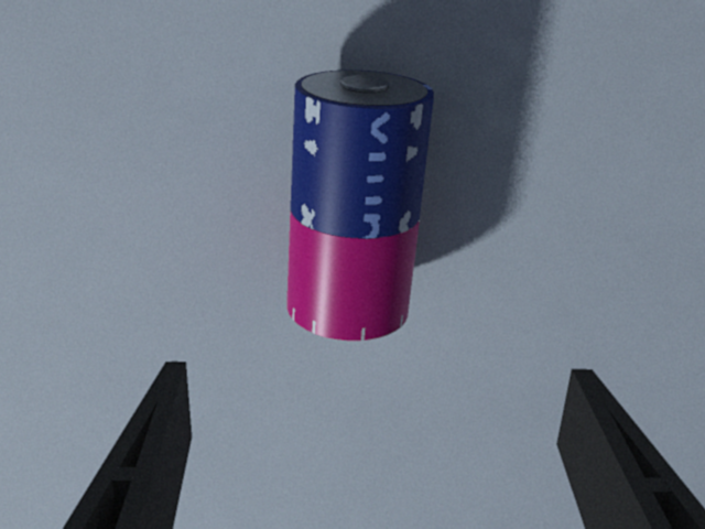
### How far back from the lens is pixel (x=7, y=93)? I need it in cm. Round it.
21

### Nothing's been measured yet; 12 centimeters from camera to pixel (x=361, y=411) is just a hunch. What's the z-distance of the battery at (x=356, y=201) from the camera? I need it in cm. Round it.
19

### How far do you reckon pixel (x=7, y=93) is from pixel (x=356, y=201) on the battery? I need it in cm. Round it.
10

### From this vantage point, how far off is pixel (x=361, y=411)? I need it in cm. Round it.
26

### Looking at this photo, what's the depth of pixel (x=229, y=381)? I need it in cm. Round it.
25

